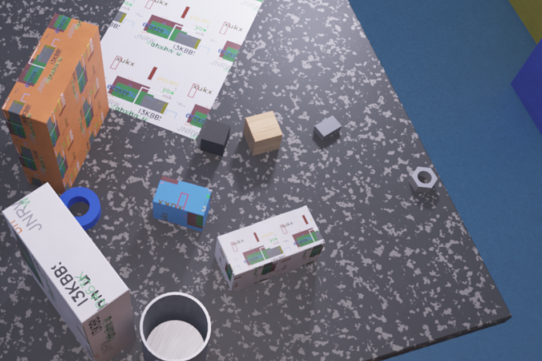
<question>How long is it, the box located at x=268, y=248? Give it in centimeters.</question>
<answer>13.9 cm.</answer>
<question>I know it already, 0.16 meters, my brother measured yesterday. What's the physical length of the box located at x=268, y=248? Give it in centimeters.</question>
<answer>16 cm.</answer>
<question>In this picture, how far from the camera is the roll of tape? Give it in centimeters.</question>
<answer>124.5 cm.</answer>
